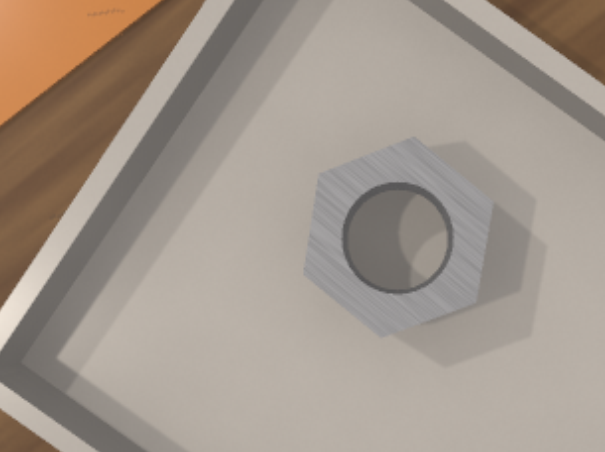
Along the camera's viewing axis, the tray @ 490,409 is 6 in out.
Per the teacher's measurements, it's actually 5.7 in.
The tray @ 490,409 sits 5.7 in from the camera.
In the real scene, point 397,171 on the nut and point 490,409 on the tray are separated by 2 in, point to point.
